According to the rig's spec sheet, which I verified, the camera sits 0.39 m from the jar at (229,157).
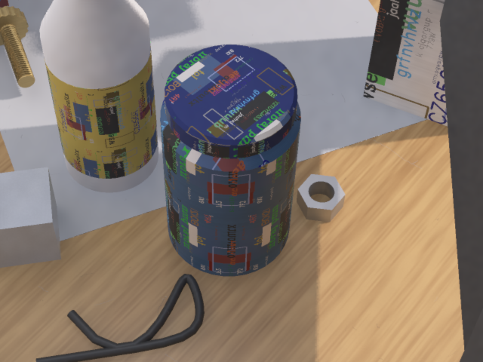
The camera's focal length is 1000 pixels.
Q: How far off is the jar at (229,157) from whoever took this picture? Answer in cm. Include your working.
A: Distance from the camera = 39.0 cm (from the question)
No estimate is needed, so the answer is 39.0 cm.
